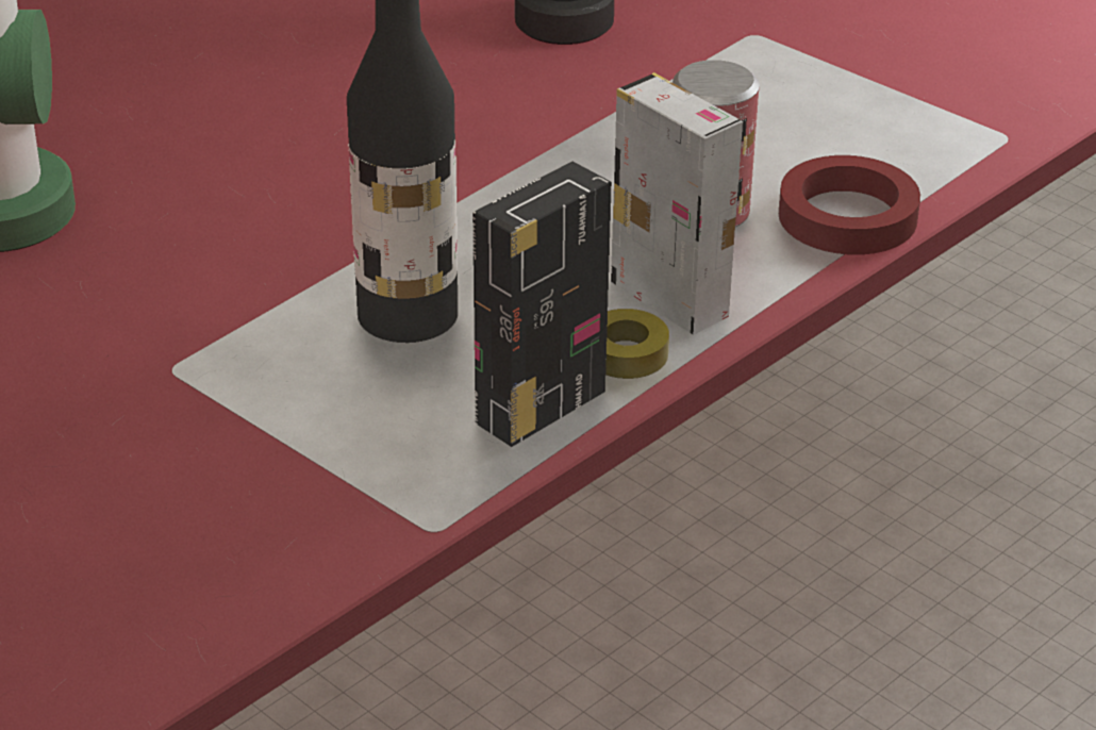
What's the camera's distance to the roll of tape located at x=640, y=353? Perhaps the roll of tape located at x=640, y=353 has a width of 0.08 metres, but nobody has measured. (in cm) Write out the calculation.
Physical span ≈ 4.4 cm
Opposite edges: (606, 343), (668, 344)
Span in the image = sqrt((668 - 606)^2 + (344 - 343)^2) = 62 px
Focal length ≈ 2290 px
Distance = focal length * physical span / span in the image = 2290 * 4.4 / 62 = 162.5 cm
